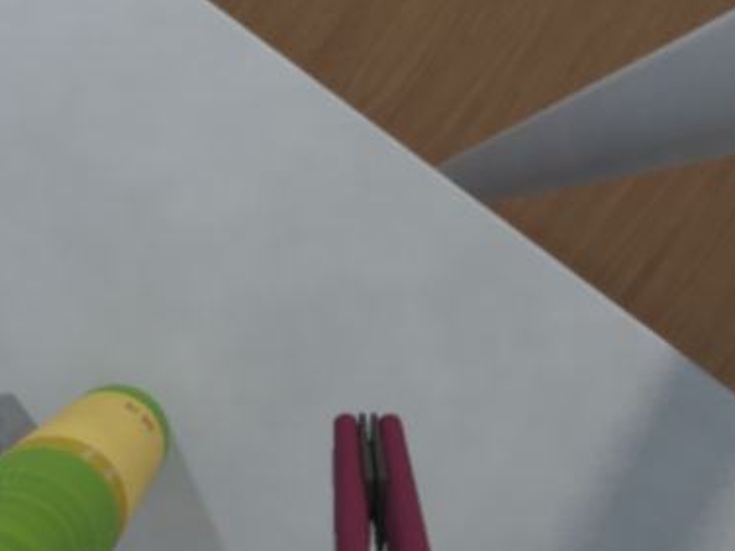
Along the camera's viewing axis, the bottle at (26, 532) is 157 mm out.
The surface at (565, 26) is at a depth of 1255 mm.
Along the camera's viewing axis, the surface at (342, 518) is 101 mm out.
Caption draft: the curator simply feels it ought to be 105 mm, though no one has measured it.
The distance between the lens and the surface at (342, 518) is 101 mm.
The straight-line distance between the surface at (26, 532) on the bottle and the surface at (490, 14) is 1262 mm.
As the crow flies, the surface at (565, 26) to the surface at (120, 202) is 1187 mm.
